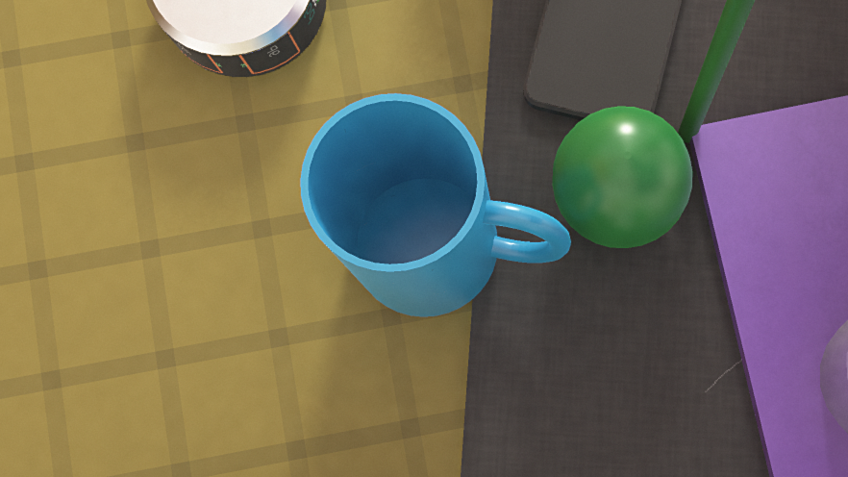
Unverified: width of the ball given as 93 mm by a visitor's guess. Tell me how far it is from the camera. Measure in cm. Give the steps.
Physical span ≈ 6.3 cm
Endpoints: (553, 176), (691, 176)
Span in the image = 691 − 553 = 138 px
Focal length ≈ 990 px
Distance from the camera = focal length × physical span ÷ span in the image = 990 × 6.3 ÷ 138 = 45.2 cm
